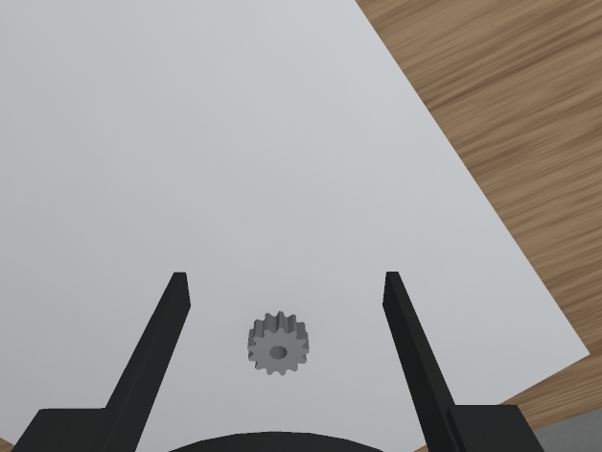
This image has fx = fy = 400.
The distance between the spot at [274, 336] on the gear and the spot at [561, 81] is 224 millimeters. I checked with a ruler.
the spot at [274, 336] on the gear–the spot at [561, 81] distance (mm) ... 224
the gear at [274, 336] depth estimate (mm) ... 261
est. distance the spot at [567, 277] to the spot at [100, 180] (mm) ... 309
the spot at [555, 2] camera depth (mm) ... 202
